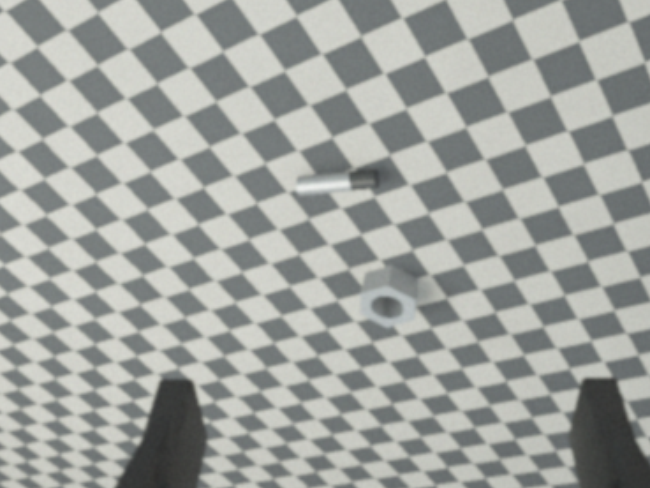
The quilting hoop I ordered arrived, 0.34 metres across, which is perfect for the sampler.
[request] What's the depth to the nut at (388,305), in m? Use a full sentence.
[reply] In camera coordinates, the nut at (388,305) has a depth of 0.449 metres.
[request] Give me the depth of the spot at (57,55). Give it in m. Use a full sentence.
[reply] The camera is separated from the spot at (57,55) by 0.376 metres.
